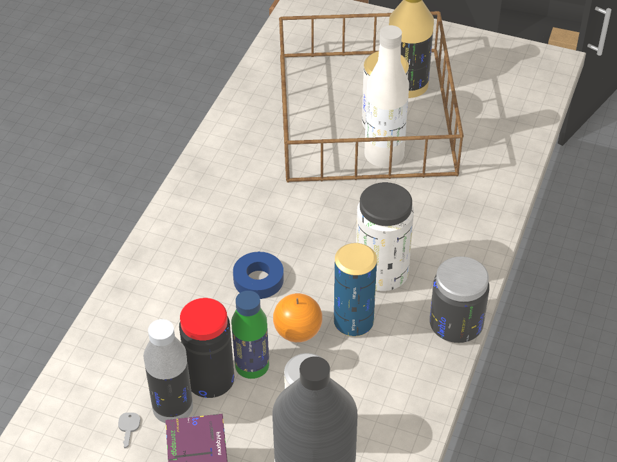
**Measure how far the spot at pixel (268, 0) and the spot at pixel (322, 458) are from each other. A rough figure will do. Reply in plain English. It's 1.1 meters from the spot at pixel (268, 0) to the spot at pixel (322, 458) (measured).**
It comes to 1.1 meters.

